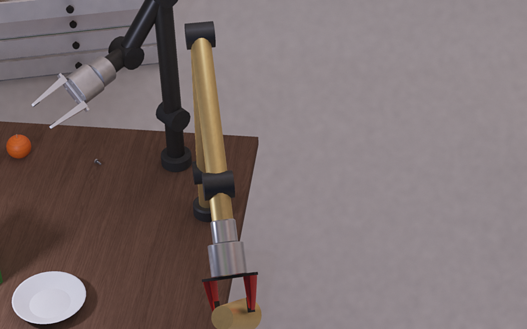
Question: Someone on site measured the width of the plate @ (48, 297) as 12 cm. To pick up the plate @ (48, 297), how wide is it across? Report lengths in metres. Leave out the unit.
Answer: 0.12

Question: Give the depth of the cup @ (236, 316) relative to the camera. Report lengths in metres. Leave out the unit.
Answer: 1.69

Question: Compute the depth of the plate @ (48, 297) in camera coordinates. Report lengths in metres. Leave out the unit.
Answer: 1.97

